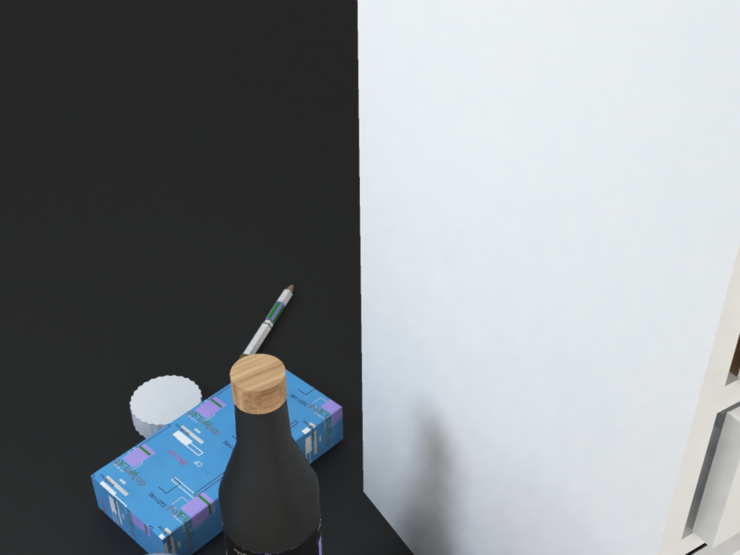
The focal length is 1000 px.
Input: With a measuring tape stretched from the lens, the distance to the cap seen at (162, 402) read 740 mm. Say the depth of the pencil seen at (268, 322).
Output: 828 mm
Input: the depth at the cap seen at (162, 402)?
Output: 740 mm
